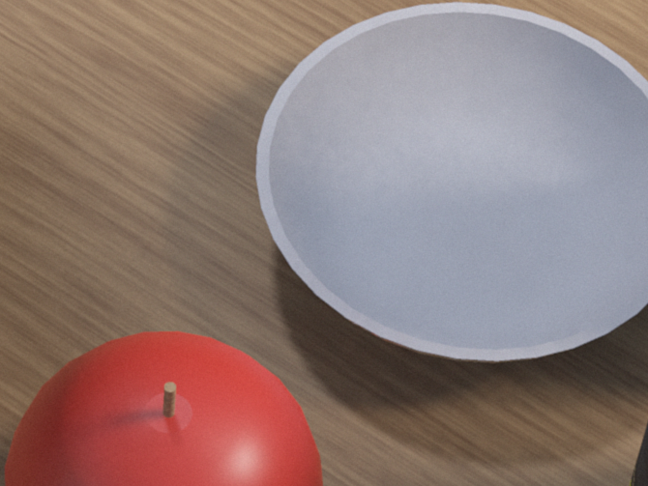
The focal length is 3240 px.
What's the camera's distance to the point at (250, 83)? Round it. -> 81 centimetres
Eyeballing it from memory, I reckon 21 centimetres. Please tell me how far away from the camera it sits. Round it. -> 81 centimetres
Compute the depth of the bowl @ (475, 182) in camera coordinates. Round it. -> 80 centimetres
